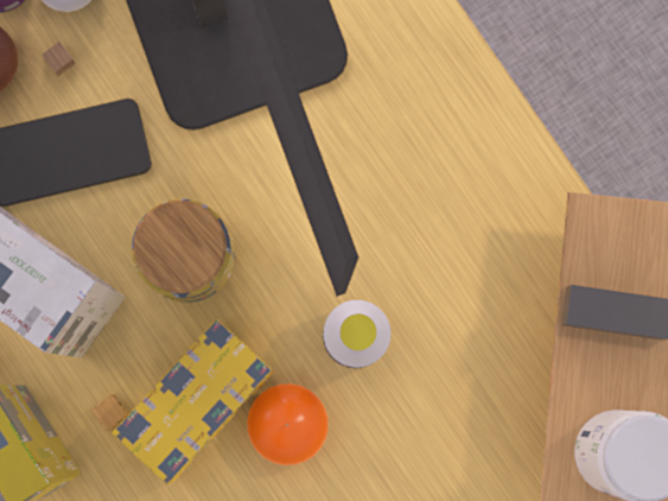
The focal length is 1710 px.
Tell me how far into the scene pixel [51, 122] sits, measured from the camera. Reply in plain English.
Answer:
1.5 meters, roughly.
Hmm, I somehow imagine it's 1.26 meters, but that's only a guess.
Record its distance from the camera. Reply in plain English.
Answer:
I'd say 1.5 meters.
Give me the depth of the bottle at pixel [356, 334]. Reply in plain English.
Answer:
Somewhere near 1.38 meters.
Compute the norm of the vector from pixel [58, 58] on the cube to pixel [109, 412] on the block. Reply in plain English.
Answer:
About 0.31 meters apart.
